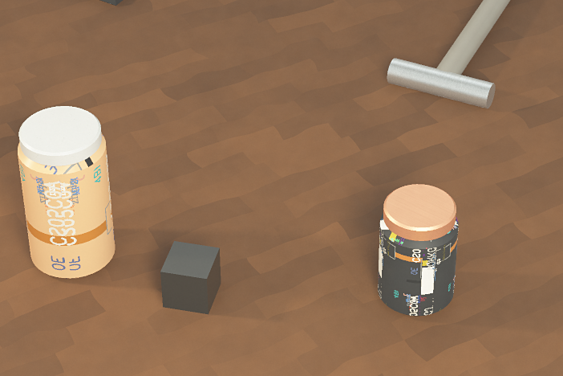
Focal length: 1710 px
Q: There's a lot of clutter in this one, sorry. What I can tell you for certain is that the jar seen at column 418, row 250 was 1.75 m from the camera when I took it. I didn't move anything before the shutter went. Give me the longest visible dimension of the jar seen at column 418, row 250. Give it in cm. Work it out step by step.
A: Distance from the camera ≈ 175.0 cm, as given
Edges: (413, 315), (421, 184)
Apparent size = √((421 − 413)² + (315 − 184)²) = 131 px
Real size = distance from the camera × apparent size ÷ focal length = 175.0 × 131 ÷ 1710 = 13.4 cm
